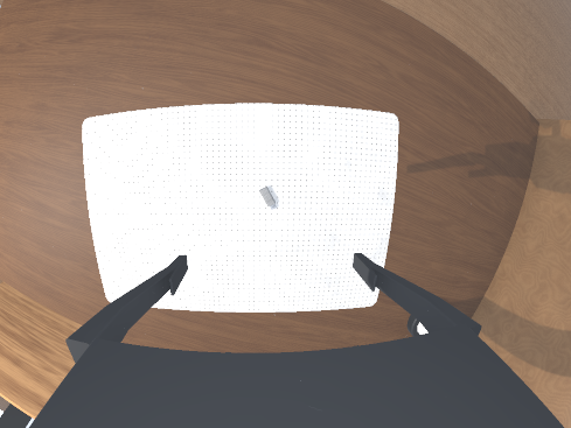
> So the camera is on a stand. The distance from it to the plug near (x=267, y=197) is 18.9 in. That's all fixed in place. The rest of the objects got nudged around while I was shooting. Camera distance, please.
18.9 in.
